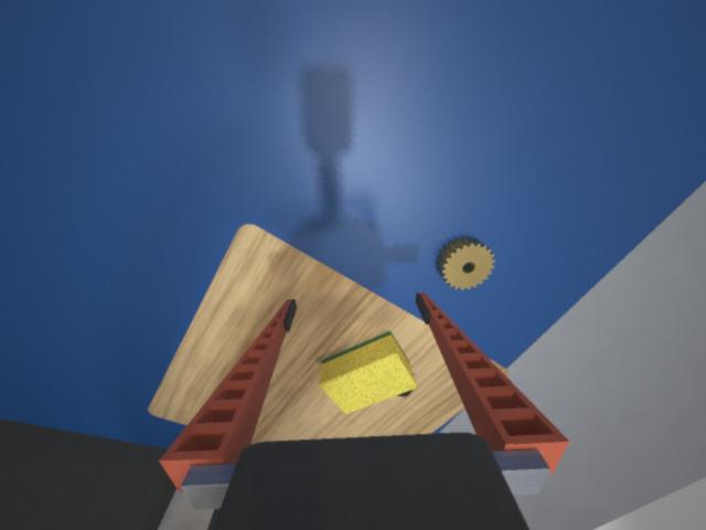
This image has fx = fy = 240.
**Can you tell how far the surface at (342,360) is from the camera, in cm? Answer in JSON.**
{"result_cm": 31.3}

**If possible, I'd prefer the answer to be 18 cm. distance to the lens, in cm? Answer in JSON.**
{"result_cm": 31.3}

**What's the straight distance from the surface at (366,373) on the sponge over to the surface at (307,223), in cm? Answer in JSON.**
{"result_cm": 18.8}

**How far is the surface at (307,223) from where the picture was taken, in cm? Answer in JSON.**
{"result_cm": 24.7}

